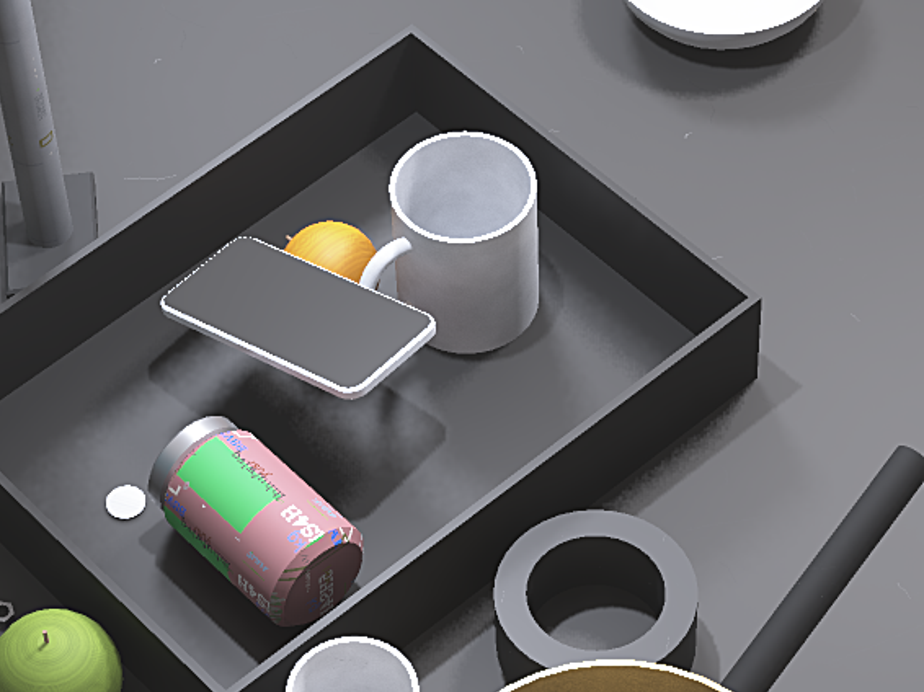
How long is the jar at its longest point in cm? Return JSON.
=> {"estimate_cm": 13}
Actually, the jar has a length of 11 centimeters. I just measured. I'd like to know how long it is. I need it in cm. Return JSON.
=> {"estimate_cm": 11}
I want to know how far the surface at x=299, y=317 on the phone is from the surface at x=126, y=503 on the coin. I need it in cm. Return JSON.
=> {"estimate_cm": 12}
